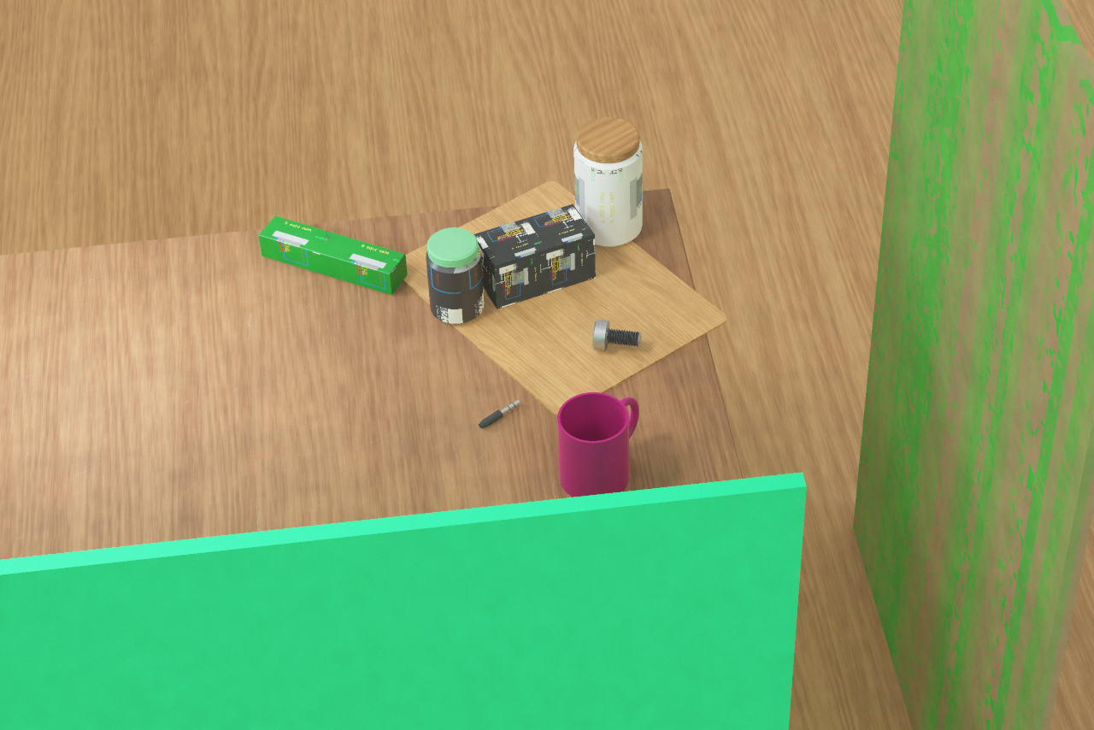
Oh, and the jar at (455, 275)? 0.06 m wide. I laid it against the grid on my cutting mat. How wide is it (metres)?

0.06 m

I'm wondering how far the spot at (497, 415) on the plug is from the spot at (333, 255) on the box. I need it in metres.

0.31 m

